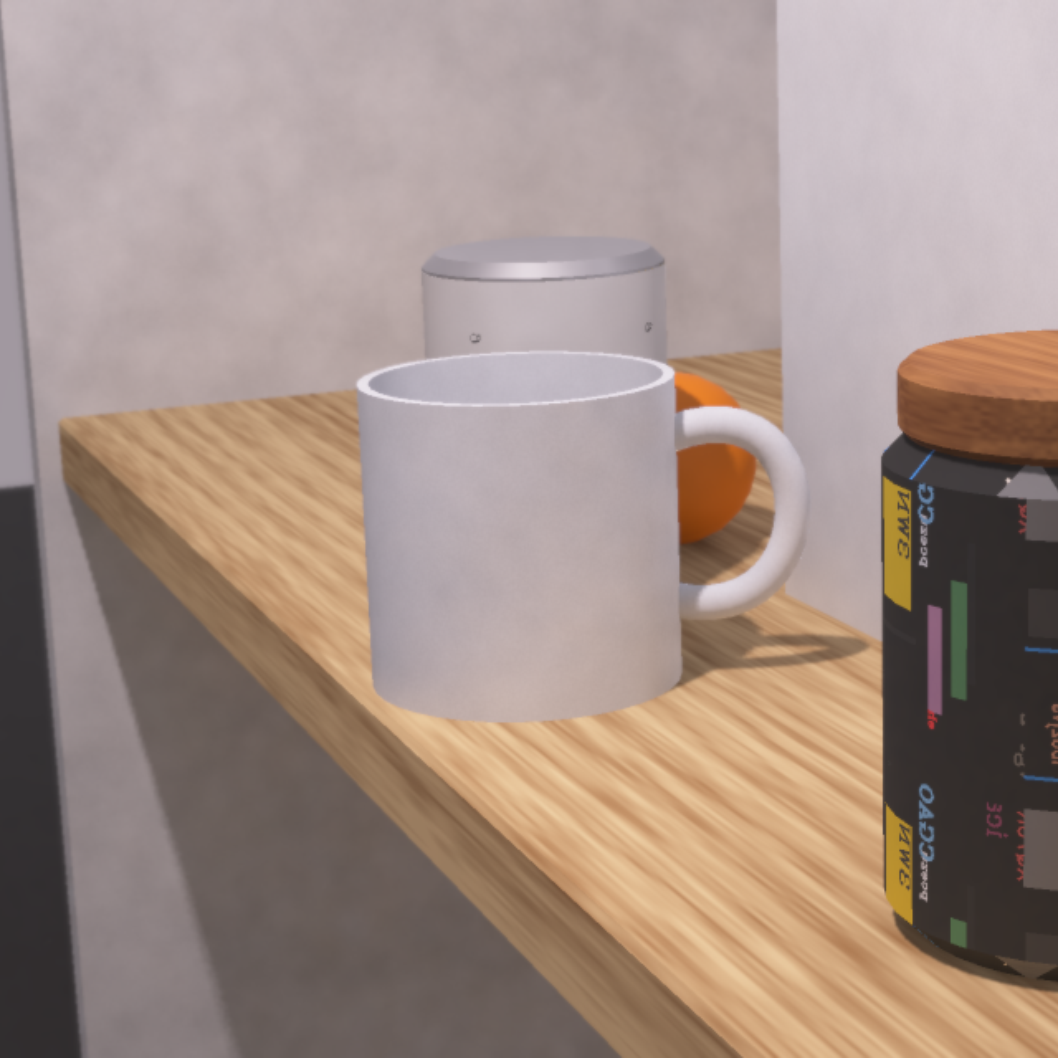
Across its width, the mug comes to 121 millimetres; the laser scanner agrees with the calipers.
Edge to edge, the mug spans 121 millimetres.
